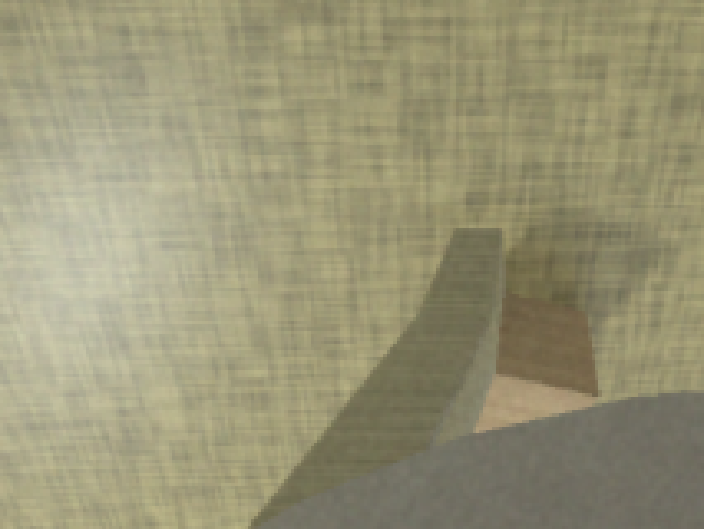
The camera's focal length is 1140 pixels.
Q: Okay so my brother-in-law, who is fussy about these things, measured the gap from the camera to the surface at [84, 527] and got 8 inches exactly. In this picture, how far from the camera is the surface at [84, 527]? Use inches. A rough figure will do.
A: 8 inches
